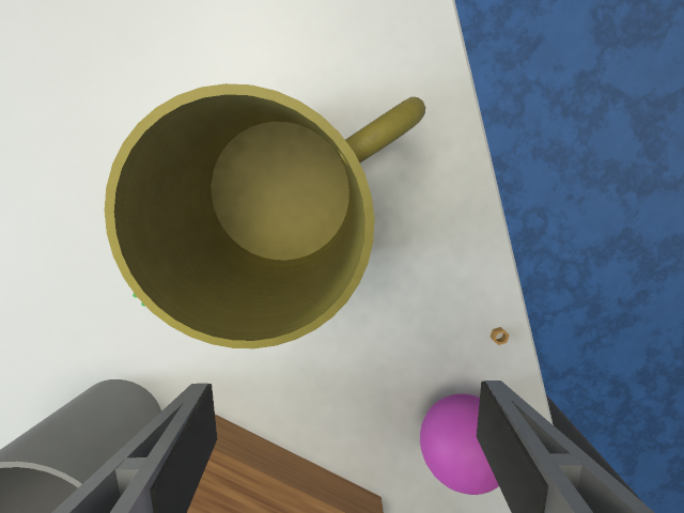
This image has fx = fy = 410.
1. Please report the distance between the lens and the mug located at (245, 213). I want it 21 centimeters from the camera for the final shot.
24 centimeters
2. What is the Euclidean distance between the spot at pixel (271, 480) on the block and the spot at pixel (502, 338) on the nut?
17.2 centimeters
